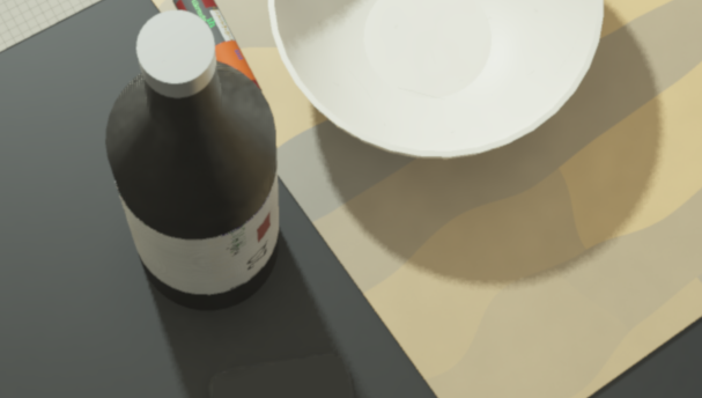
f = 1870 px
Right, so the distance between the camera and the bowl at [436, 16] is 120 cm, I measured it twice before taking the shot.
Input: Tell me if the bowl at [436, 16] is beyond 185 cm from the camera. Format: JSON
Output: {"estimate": false}
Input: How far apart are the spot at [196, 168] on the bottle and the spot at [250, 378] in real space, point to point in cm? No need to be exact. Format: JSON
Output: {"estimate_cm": 25}
